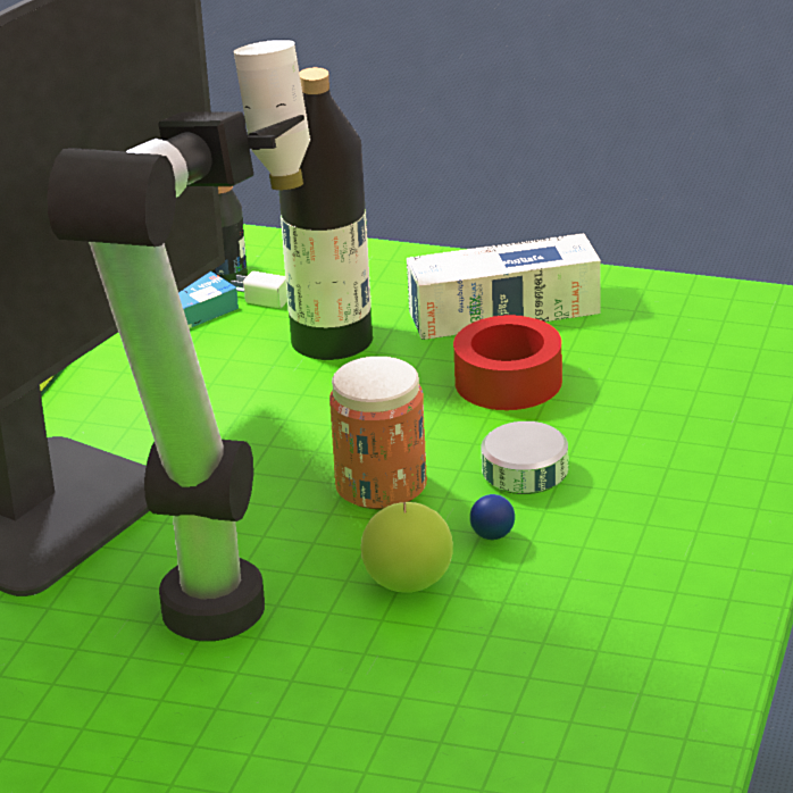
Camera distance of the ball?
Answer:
220 centimetres
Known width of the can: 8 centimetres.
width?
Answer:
8 centimetres
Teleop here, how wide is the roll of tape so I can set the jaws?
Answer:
11 centimetres
